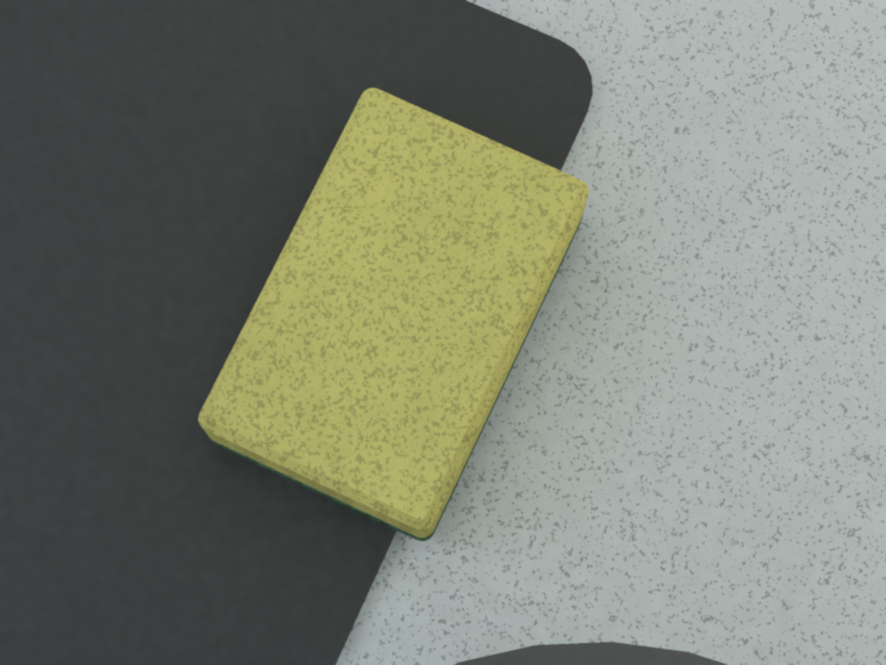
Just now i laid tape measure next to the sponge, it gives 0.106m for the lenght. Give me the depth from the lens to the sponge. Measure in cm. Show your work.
Real size ≈ 10.6 cm (as stated)
Edge pixels: (309, 489), (477, 134)
Apparent size = √((477 - 309)² + (489 - 134)²) = 393 px
Focal length ≈ 1840 px
Distance = focal length × real size / apparent size = 1840 × 10.6 / 393 = 49.6 cm
